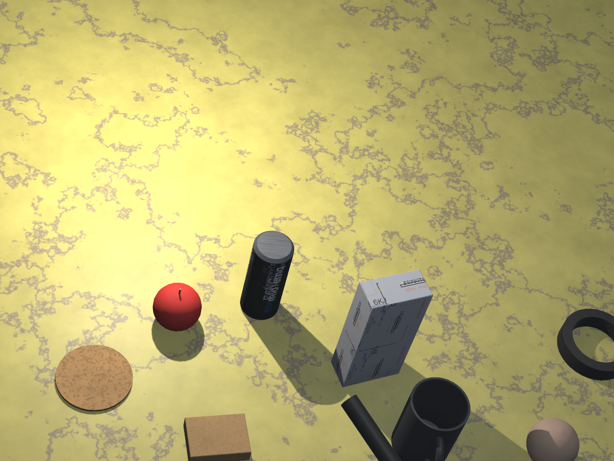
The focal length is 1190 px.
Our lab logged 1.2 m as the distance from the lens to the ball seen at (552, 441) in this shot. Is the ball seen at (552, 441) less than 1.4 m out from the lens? Yep.
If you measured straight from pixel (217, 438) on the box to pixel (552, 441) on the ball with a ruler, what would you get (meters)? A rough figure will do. 0.3
